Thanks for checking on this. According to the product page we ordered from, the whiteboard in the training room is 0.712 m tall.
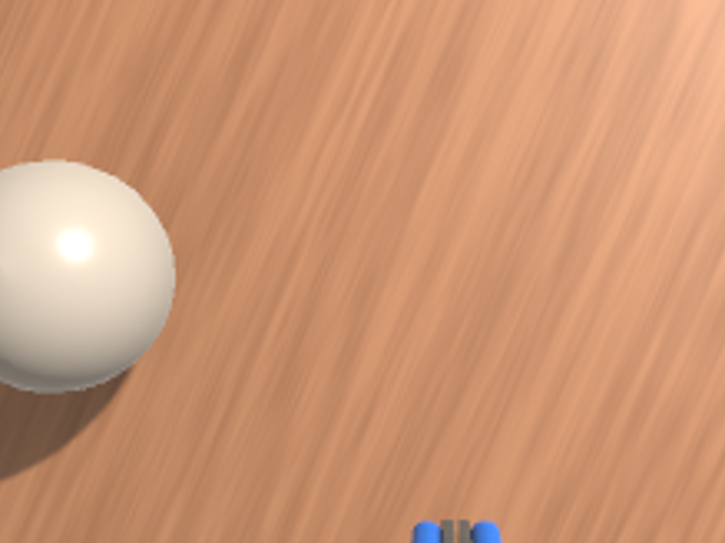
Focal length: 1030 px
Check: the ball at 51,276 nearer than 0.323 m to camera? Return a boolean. True
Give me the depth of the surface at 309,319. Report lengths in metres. 0.324
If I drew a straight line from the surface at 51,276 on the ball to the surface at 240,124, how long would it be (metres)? 0.088
